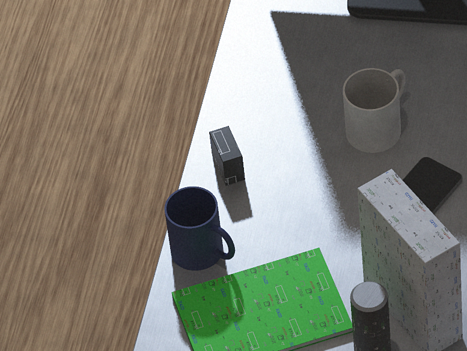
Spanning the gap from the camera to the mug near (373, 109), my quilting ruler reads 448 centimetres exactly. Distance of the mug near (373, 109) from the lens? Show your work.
Depth ≈ 448.0 cm, as given
There's nothing to calculate: the depth is 448.0 cm.
